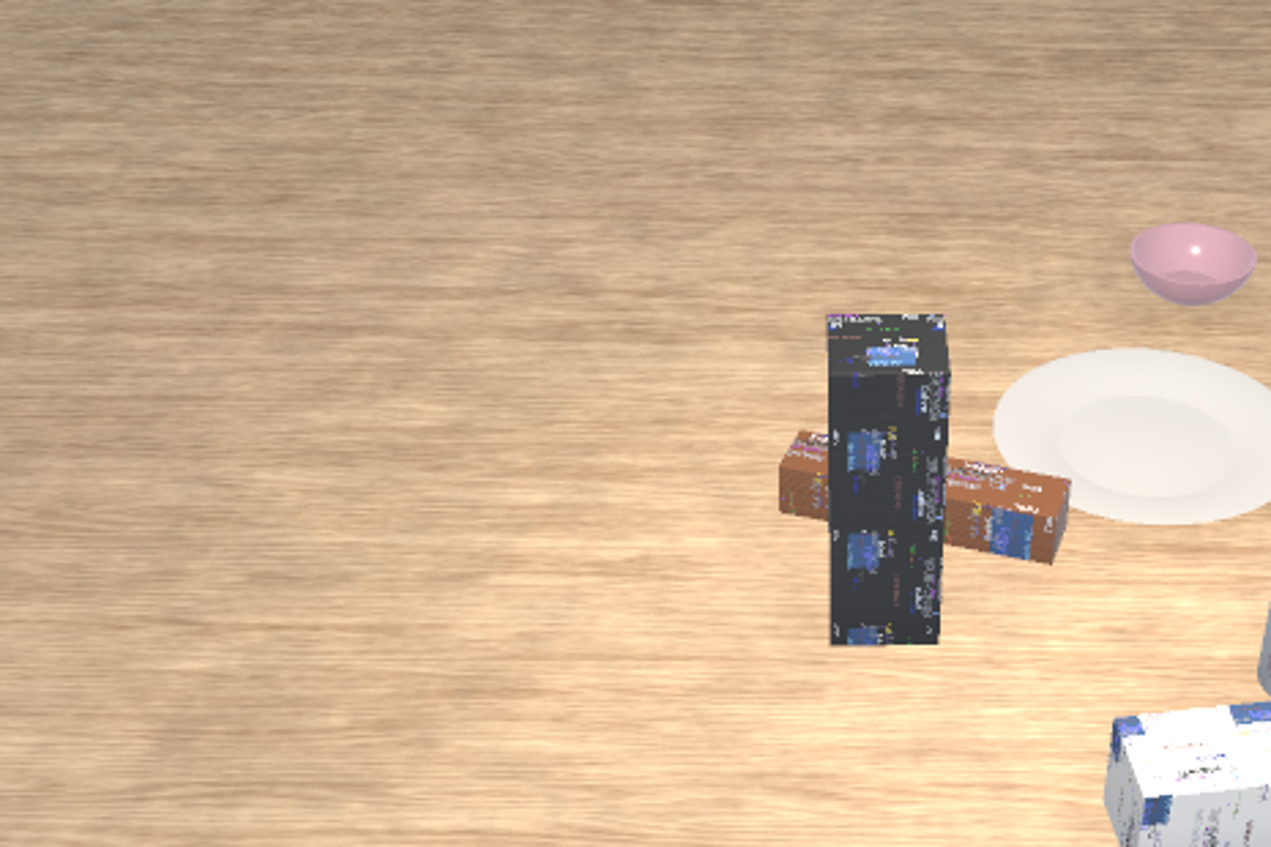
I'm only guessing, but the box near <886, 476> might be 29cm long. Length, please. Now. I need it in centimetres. 22
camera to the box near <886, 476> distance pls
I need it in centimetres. 111.5
